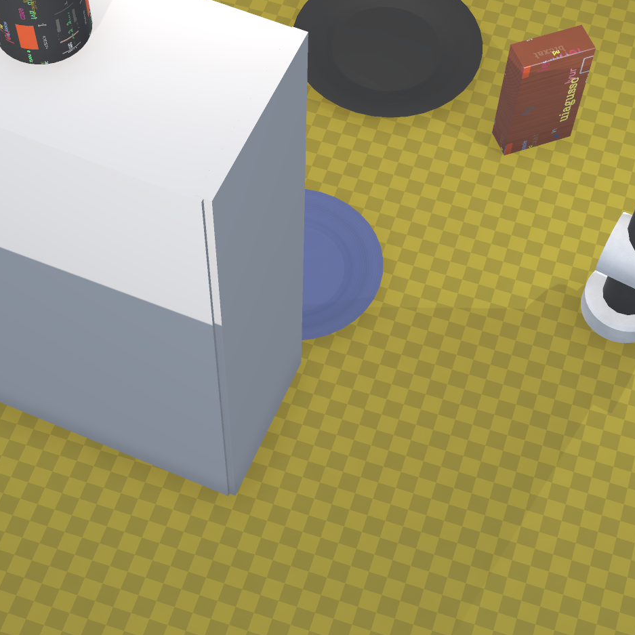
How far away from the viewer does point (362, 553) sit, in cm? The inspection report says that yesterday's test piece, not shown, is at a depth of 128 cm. I'd estimate 150.3cm.
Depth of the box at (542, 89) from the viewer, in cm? The box at (542, 89) sits about 167.6cm away.
